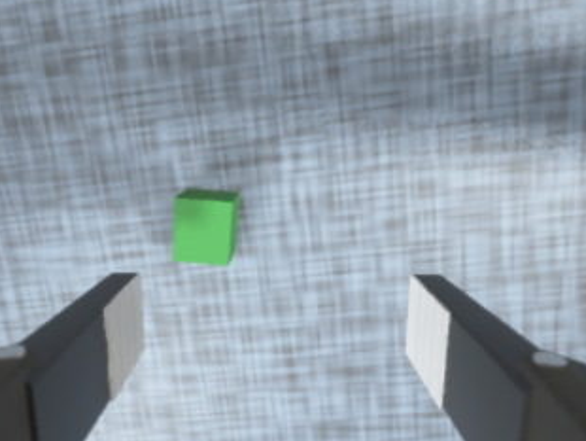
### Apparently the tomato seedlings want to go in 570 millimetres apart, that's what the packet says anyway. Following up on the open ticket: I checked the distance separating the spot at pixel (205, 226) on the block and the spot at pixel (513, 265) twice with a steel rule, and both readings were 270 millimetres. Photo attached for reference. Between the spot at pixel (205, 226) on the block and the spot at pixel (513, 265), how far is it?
270 millimetres

